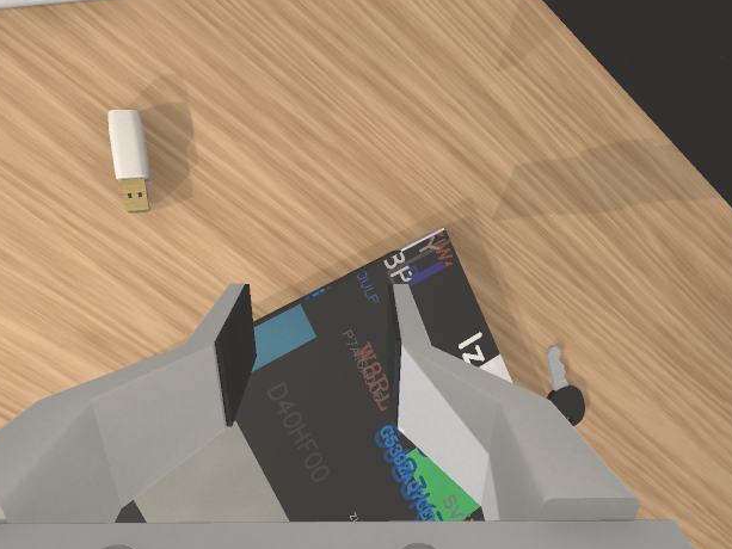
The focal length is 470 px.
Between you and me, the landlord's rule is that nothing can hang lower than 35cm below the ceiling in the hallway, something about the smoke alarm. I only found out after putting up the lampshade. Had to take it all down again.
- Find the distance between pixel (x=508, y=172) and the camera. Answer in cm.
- 23.7 centimeters.
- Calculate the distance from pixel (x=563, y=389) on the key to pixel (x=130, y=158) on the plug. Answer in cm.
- 22.7 centimeters.
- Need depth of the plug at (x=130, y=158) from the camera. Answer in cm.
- 17.3 centimeters.
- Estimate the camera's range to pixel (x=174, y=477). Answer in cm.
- 17.8 centimeters.
